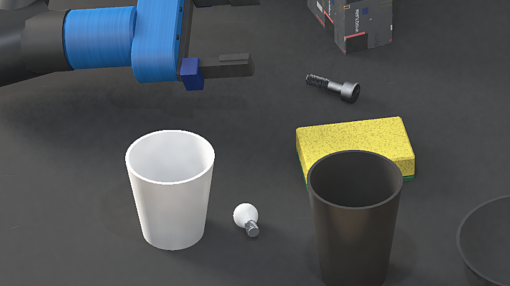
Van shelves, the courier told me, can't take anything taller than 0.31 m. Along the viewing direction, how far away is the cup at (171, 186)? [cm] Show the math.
True size ≈ 7.4 cm
Edges: (131, 183), (208, 195)
Size in the image = √((208 − 131)² + (195 − 183)²) = 78 px
Focal length ≈ 2390 px
Depth = focal length × true size ÷ size in the image = 2390 × 7.4 ÷ 78 = 226.7 cm
